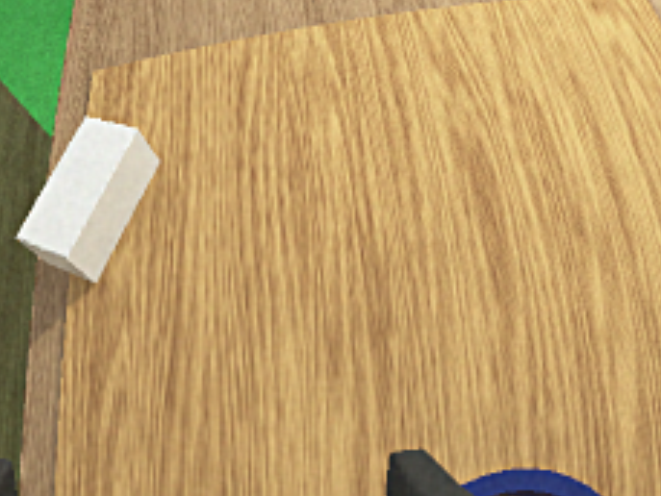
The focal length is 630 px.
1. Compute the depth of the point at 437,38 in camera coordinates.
Somewhere near 34.4 centimetres.
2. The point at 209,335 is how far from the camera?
It's 28.7 centimetres away.
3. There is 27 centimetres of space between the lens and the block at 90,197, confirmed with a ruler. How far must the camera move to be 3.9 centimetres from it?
Going by the figure you gave, it's 23.1 centimetres.
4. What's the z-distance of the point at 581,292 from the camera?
That's 26.1 centimetres.
